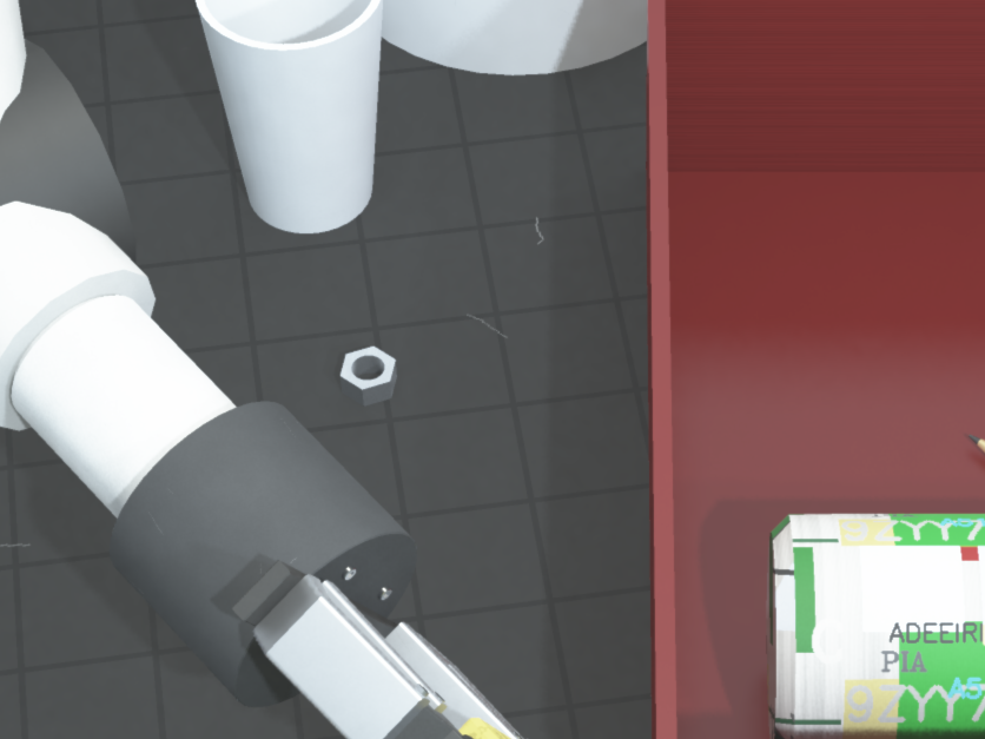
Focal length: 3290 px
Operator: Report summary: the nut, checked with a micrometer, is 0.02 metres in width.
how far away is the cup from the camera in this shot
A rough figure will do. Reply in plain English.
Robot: Along the camera's viewing axis, the cup is 1.16 metres out.
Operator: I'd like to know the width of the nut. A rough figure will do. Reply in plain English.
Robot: The nut measures 0.02 metres across.
